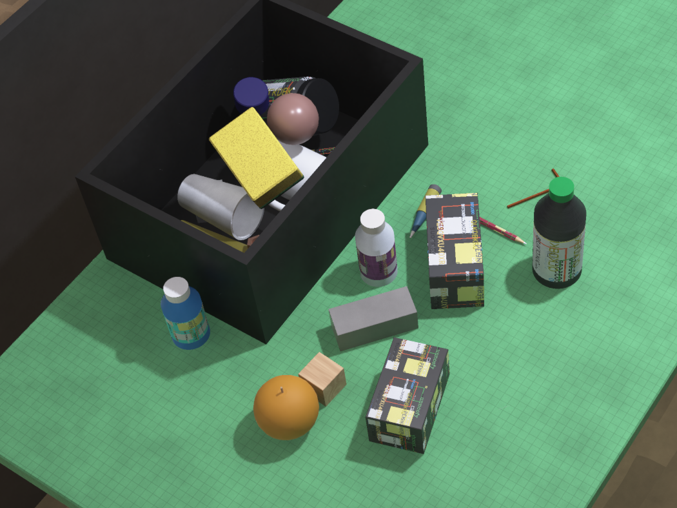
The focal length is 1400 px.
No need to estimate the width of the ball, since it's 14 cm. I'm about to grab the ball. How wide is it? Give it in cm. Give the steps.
Real size = 14.0 cm (as stated)
Answer: 14.0 cm
